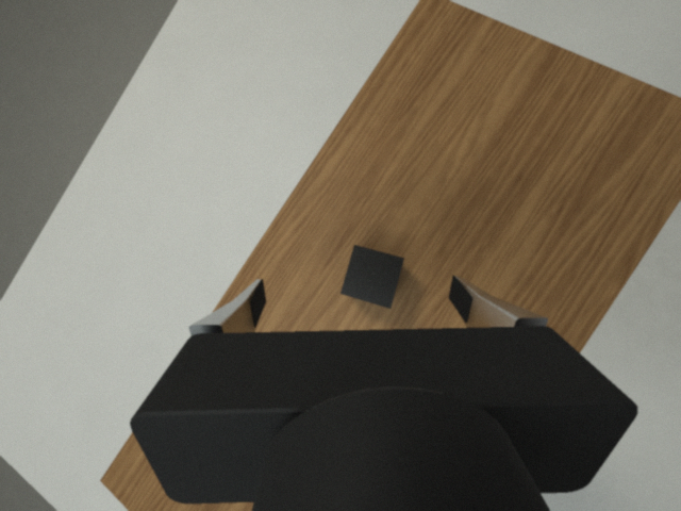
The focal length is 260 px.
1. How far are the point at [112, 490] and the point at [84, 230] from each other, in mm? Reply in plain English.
307 mm
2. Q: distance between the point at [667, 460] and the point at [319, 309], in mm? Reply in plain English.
roughly 332 mm
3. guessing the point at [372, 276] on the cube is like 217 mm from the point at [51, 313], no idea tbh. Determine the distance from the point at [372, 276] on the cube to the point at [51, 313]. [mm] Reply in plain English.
Straight line: 409 mm.
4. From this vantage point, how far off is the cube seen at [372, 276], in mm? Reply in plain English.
Depth: 234 mm.
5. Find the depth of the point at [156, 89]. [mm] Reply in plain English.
It's about 345 mm away.
